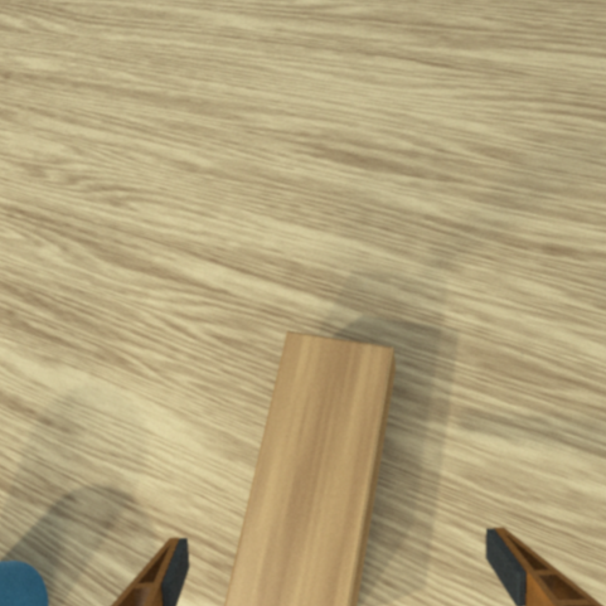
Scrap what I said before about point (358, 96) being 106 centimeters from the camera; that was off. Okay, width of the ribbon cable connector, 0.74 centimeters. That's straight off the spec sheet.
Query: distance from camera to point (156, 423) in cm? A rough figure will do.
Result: ~28 centimeters
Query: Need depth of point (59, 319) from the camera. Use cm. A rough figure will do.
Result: ~32 centimeters
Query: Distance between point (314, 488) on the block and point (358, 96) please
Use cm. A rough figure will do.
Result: ~25 centimeters
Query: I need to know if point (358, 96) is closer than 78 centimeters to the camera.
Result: yes
